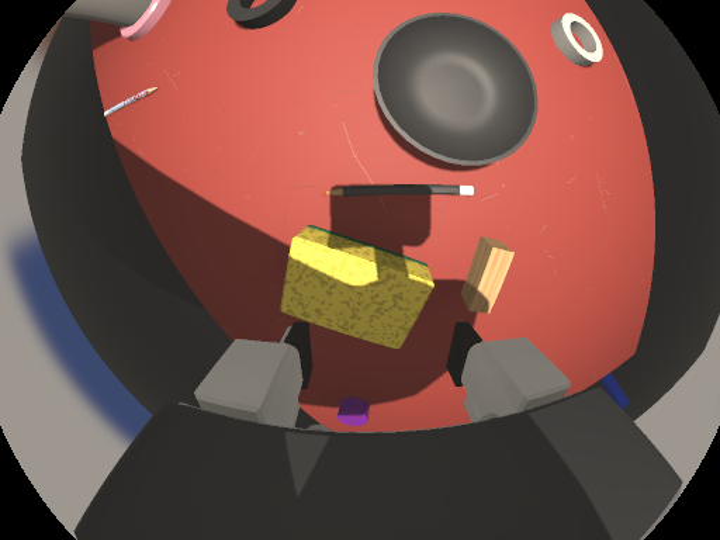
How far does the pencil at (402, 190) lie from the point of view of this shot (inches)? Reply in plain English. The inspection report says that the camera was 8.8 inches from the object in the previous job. Looks like 6.5 inches.
